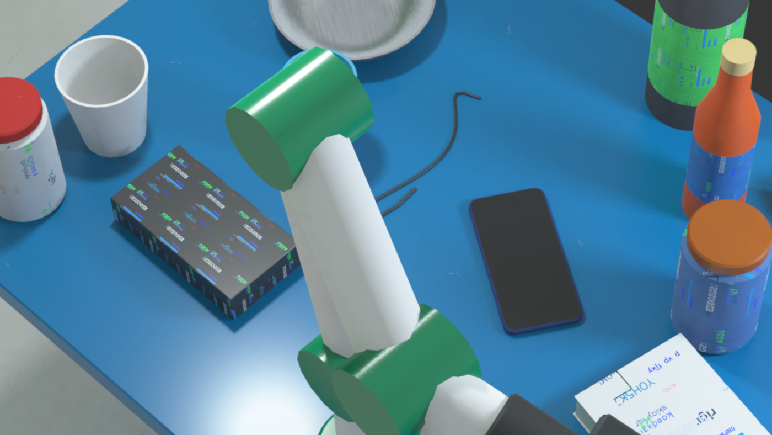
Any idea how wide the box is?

0.1 metres.

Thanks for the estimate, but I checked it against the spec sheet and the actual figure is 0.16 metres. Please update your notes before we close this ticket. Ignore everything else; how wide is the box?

0.16 metres.

